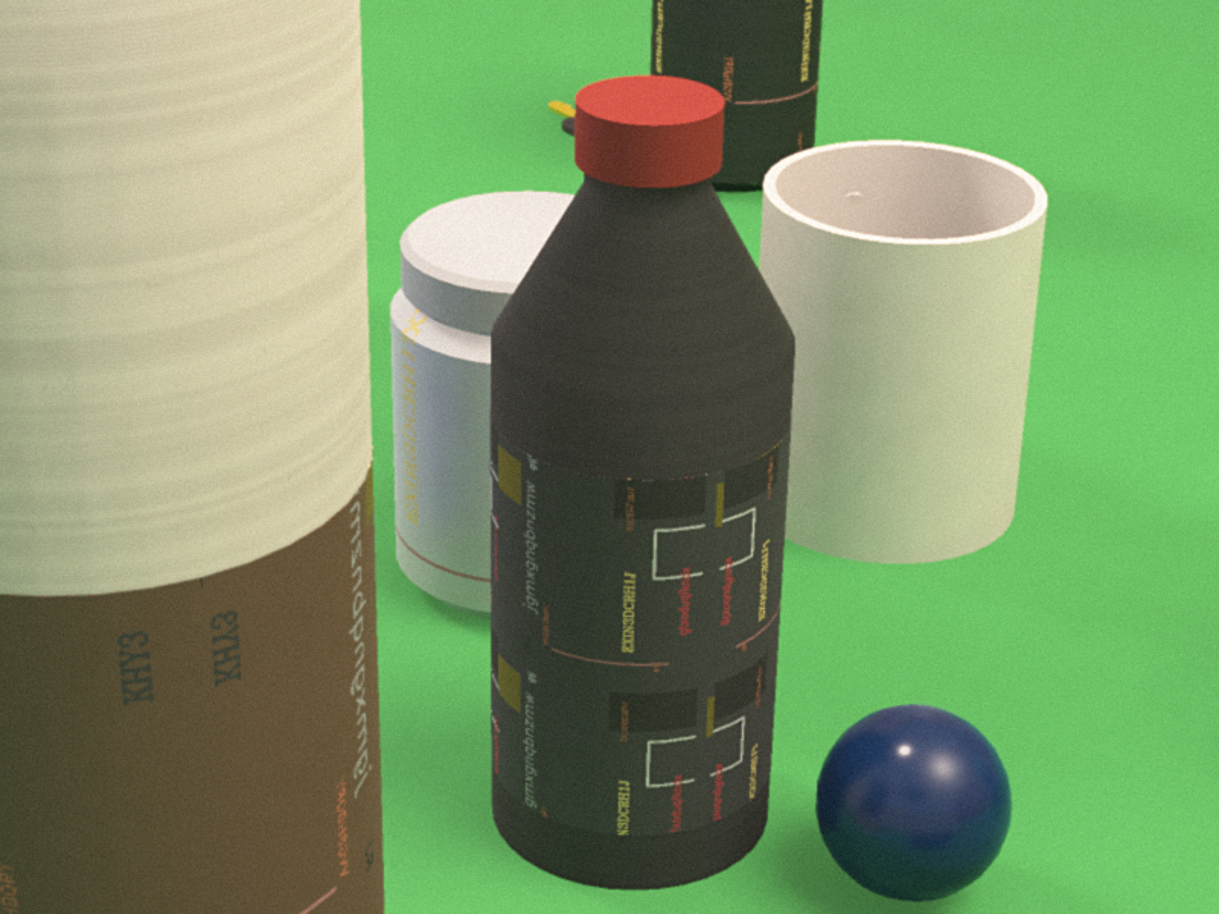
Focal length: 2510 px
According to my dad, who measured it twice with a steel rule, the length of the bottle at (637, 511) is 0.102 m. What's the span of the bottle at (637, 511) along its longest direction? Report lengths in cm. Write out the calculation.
Real size = 10.2 cm (given)
Answer: 10.2 cm
